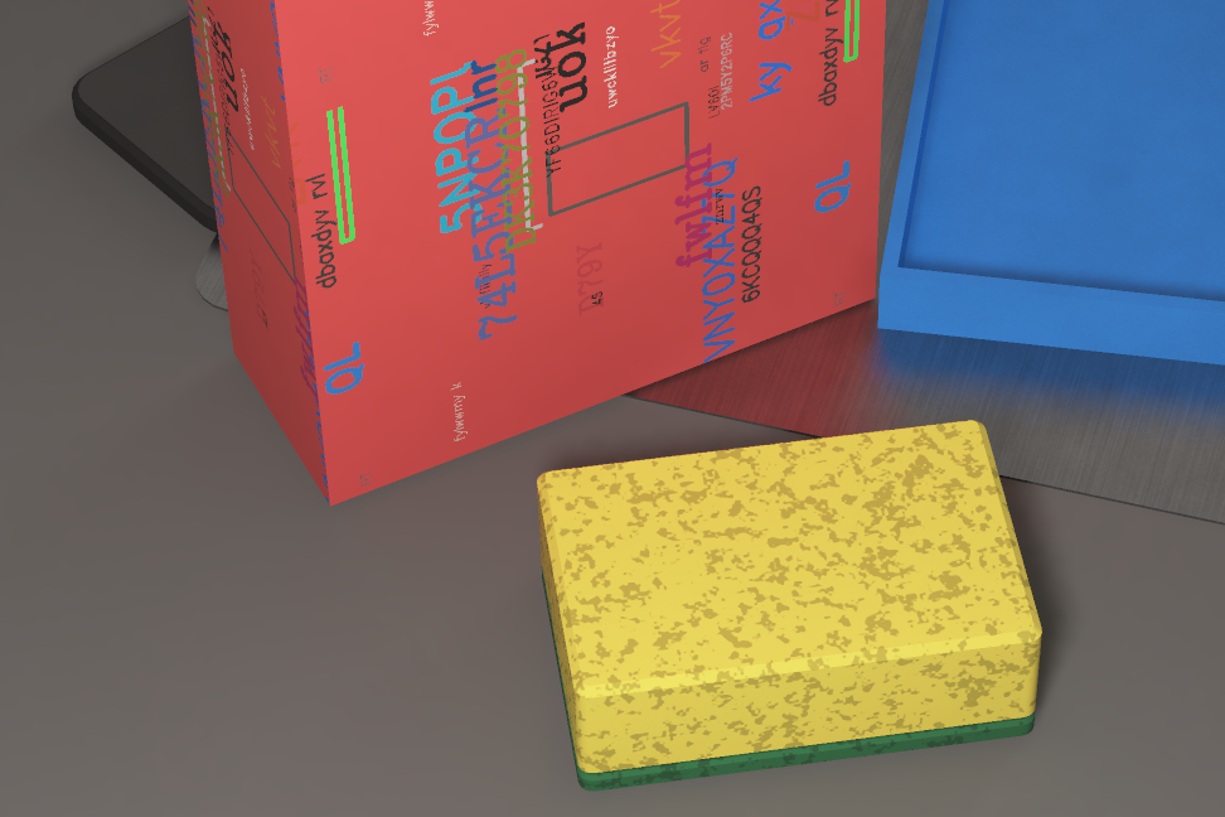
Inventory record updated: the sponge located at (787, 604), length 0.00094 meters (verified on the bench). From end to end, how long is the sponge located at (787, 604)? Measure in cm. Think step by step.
0.00094 meters can't be right, so I'll go by the picture.
Depth ≈ 96.9 cm
Endpoints: (553, 633), (1025, 572)
Size in the image = sqrt((1025 - 553)^2 + (633 - 572)^2) = 476 px
Focal length ≈ 4120 px
Real size = depth * size in the image / focal length = 96.9 * 476 / 4120 = 11.2 cm
